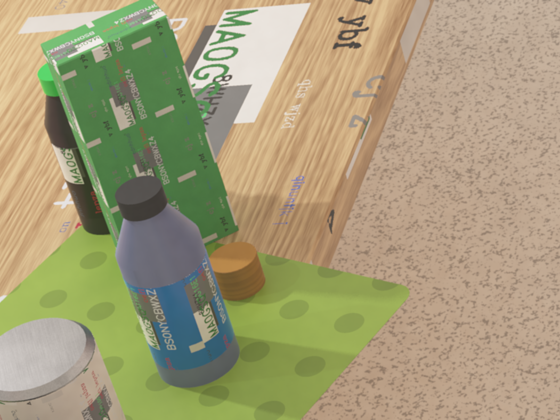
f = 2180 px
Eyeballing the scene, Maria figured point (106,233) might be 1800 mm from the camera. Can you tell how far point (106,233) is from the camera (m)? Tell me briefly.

Point (106,233) sits 1.56 m from the camera.

